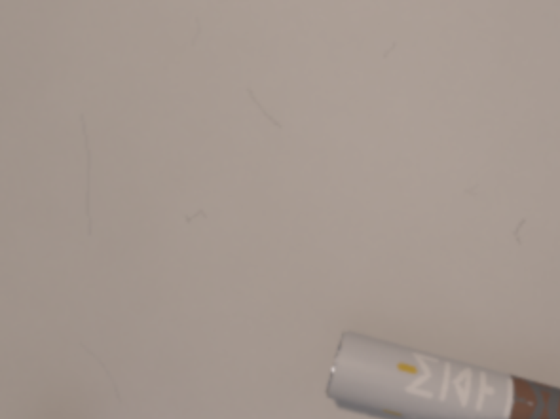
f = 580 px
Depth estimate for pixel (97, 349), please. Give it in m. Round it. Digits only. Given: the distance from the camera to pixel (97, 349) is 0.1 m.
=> 0.1
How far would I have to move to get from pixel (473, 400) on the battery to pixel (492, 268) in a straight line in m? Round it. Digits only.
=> 0.02
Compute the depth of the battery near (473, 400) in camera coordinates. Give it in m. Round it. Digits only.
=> 0.08
